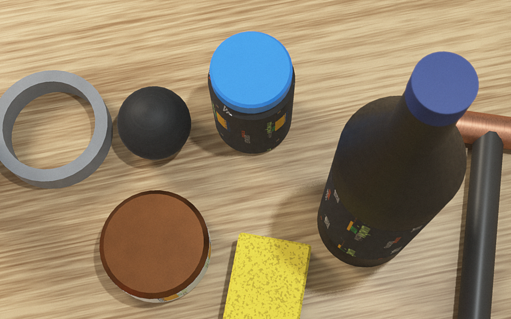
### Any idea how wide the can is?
Something like 0.084 metres.

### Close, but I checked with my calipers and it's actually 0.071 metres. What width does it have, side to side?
0.071 metres

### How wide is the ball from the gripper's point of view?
0.049 metres wide.

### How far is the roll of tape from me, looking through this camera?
The depth is 0.557 metres.

